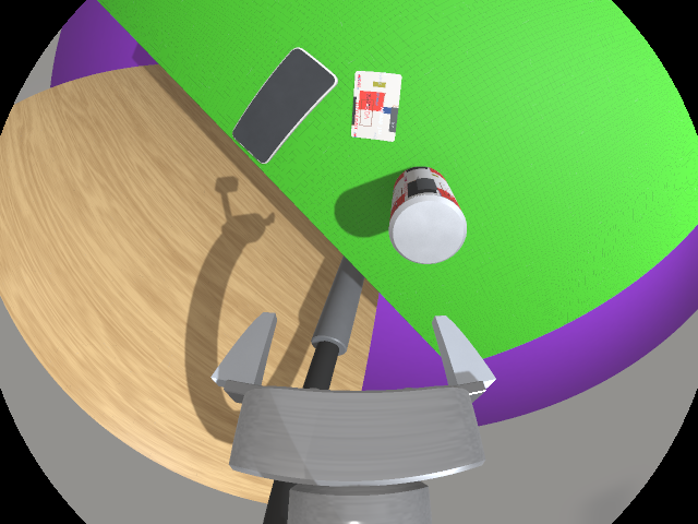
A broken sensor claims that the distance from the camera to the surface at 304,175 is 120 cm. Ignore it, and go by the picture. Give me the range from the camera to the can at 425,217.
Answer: 19 cm
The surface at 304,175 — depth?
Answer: 30 cm
